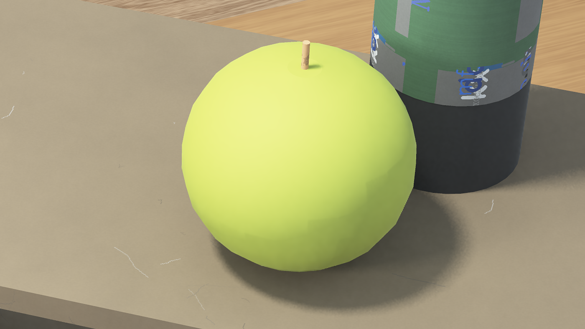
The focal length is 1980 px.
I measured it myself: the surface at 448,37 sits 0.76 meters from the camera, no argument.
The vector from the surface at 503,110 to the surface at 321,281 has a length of 0.103 meters.
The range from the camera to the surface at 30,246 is 0.767 meters.
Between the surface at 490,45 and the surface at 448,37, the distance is 0.017 meters.
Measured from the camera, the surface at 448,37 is 0.76 meters away.
